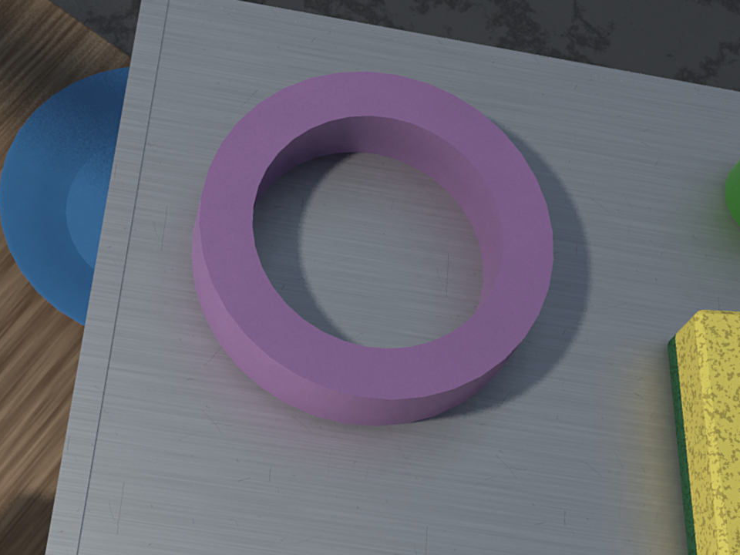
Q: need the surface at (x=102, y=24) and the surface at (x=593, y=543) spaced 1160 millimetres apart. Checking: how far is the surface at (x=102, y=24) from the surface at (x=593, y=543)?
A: around 1607 millimetres
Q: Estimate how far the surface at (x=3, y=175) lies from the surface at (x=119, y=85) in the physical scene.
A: around 96 millimetres
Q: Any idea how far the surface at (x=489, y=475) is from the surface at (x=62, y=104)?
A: around 595 millimetres
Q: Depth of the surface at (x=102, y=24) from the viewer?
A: around 2018 millimetres
